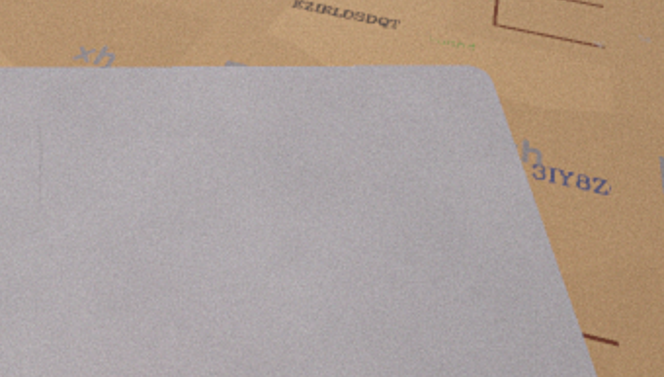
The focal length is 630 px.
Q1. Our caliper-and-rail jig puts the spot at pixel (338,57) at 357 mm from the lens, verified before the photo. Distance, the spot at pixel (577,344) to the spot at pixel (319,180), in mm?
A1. 132

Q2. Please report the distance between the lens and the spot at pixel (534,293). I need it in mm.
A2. 279

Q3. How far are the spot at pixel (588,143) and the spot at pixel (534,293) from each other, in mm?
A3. 101

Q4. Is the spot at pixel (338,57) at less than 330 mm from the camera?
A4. No

